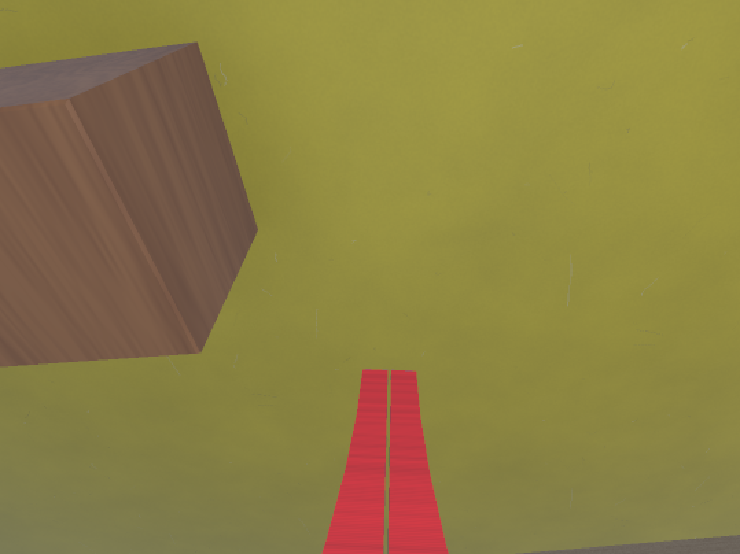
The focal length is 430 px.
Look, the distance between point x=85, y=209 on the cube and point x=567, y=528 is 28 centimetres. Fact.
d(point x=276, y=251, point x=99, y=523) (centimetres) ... 23.4
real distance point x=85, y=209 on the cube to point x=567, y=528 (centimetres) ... 28
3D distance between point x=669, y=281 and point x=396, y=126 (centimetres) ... 10.2
